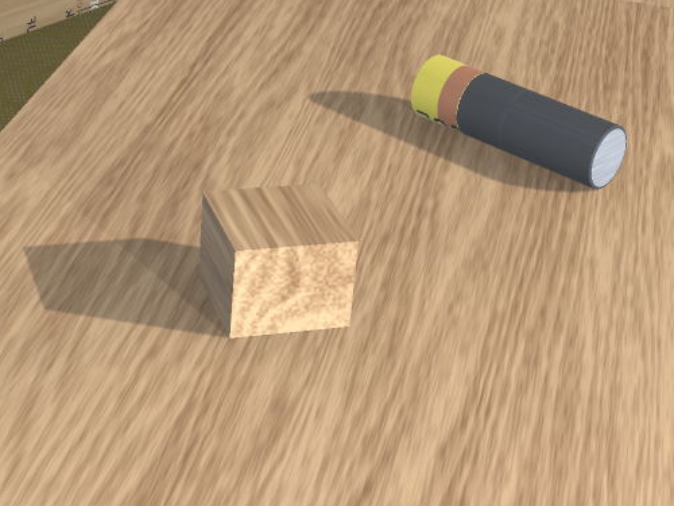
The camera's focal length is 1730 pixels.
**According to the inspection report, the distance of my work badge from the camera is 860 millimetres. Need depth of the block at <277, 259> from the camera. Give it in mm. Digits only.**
434

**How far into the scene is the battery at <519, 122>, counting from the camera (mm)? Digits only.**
538

